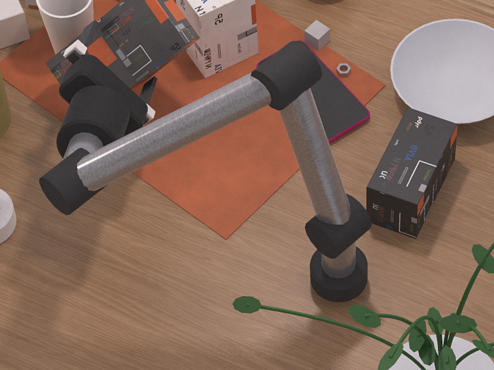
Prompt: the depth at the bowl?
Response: 2.49 m.

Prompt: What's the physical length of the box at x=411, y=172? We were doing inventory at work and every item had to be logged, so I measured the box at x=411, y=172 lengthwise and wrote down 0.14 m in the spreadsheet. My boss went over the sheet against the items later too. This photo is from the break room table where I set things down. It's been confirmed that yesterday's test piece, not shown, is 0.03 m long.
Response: 0.14 m.

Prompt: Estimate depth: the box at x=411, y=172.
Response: 2.17 m.

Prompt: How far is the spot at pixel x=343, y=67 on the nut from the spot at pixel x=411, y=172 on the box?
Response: 0.22 m.

